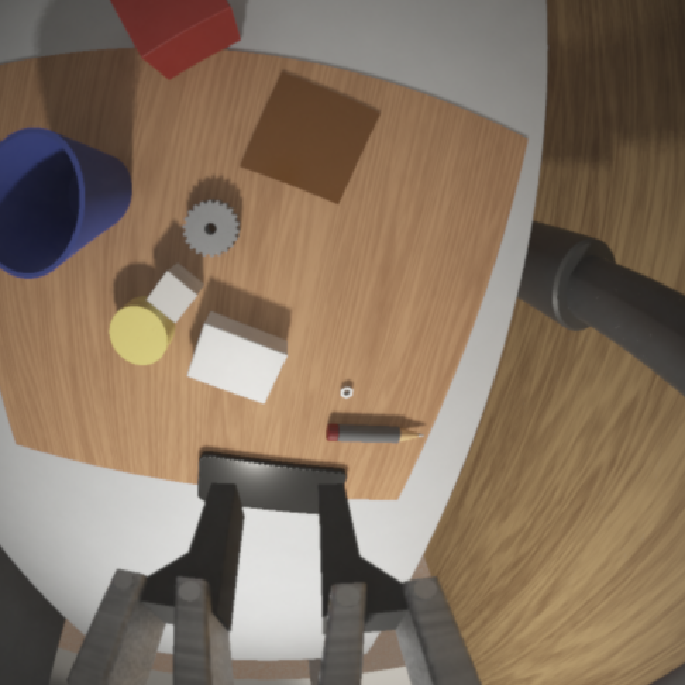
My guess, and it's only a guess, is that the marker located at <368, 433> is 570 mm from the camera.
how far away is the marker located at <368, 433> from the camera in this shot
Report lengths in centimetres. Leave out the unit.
31.4
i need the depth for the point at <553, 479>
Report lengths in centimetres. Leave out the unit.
50.2
